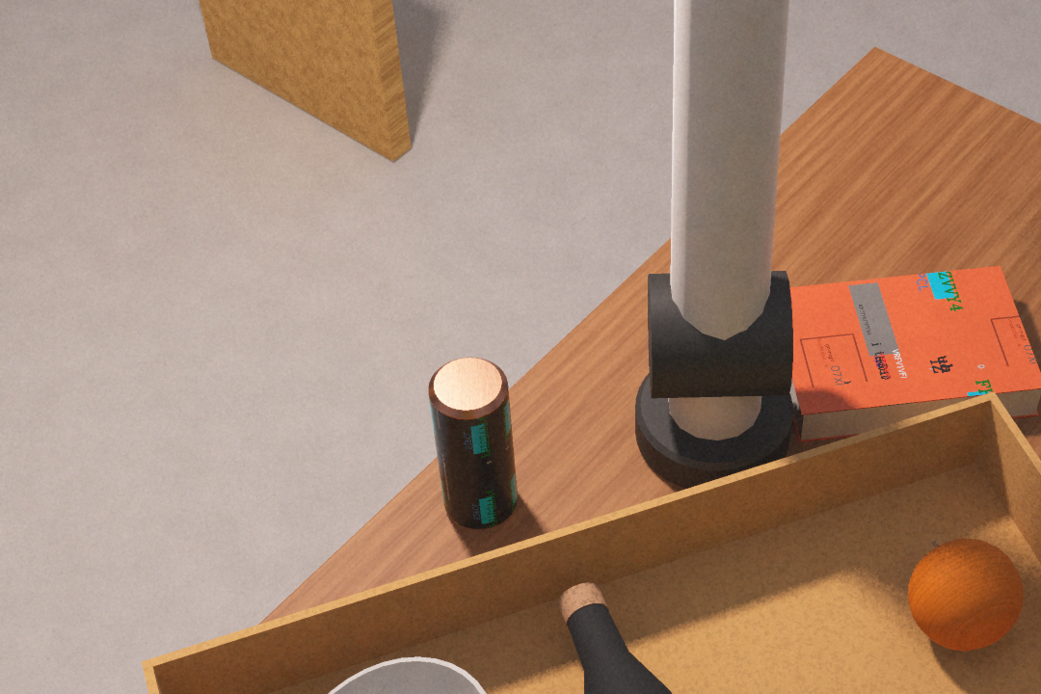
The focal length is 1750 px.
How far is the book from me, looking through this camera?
1309 mm.
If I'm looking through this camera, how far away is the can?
1166 mm.
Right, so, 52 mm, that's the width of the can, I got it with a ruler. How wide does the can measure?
52 mm.
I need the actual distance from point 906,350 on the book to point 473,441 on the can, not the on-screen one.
349 mm.
